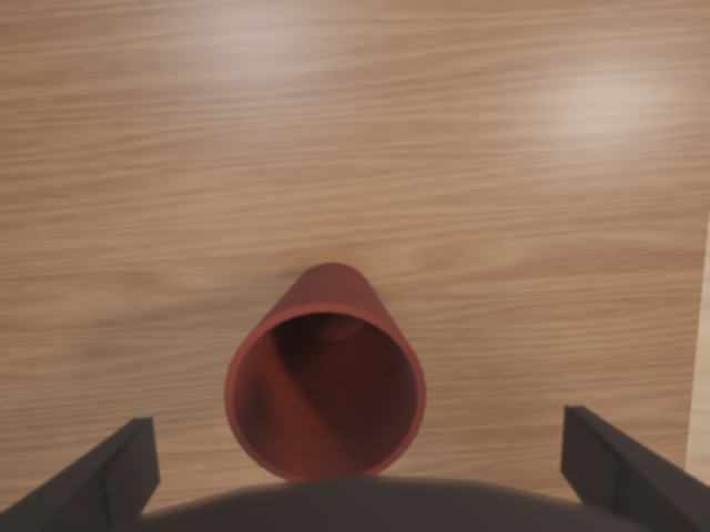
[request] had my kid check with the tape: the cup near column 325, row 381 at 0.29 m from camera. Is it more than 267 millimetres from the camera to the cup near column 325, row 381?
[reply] yes
